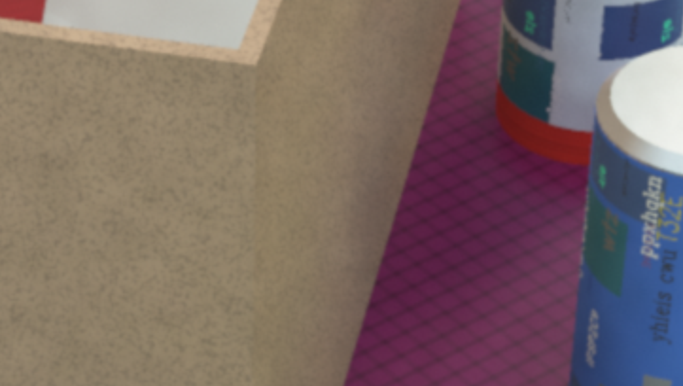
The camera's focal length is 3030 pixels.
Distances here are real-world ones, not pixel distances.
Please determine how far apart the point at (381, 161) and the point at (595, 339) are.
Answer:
10.6cm
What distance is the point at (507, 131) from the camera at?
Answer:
109.4cm
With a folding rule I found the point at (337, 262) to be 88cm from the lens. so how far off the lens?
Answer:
88cm
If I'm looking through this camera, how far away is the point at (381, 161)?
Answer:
94.6cm
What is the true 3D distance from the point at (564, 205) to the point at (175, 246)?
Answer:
29.3cm
